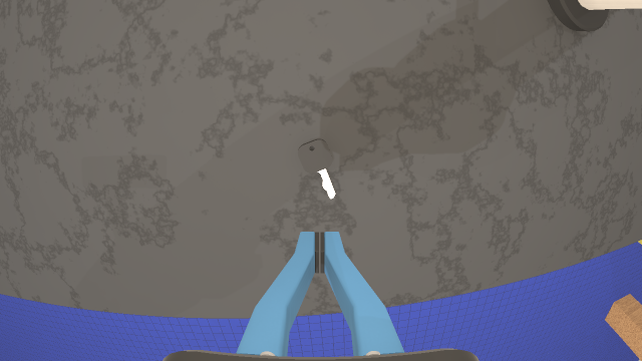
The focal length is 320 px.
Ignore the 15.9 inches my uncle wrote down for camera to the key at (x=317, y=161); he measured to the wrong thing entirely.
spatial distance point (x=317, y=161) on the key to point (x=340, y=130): 1.2 inches.
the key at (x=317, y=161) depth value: 10 inches.
